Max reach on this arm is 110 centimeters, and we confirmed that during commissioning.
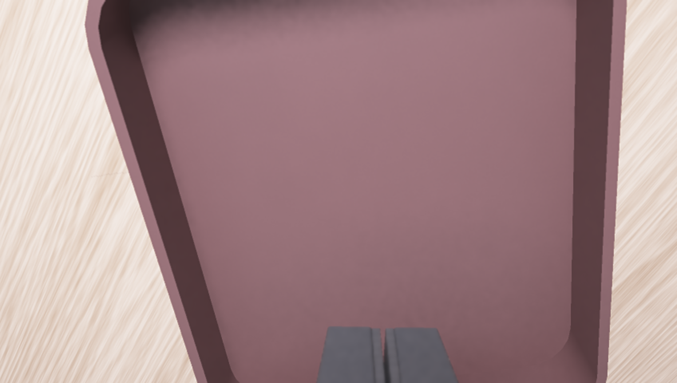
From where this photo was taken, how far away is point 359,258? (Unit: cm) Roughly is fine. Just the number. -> 25
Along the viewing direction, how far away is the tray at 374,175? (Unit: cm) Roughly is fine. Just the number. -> 23
